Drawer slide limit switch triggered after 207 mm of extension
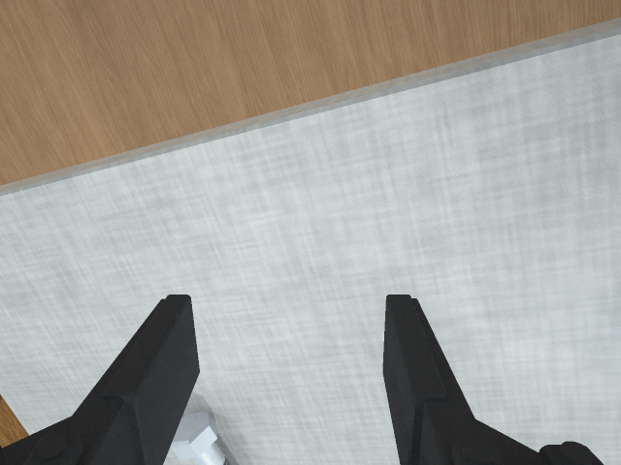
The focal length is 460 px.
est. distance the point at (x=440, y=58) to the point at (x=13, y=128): 1056 mm
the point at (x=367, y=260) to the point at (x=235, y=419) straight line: 145 mm
